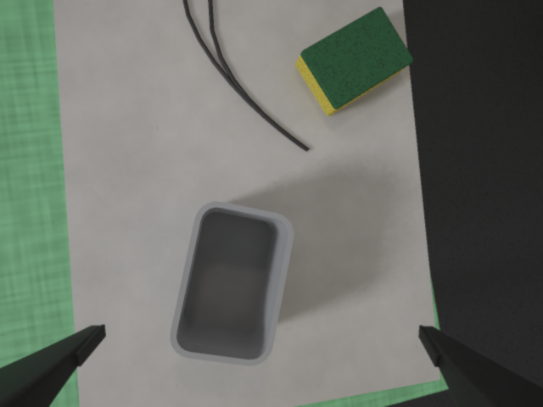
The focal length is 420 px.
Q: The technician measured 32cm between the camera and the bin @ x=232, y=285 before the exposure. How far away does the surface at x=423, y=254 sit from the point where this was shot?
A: roughly 34.6cm
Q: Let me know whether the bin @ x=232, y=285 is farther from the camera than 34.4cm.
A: no
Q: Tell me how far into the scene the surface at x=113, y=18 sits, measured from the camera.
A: roughly 32.2cm
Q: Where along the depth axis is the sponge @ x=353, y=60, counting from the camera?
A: roughly 32cm
